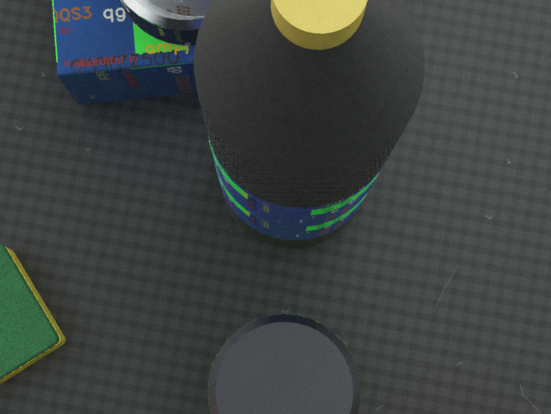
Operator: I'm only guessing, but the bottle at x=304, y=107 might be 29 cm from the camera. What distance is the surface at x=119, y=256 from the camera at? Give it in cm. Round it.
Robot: 61 cm.
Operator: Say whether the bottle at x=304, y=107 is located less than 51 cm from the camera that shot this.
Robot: Yes.
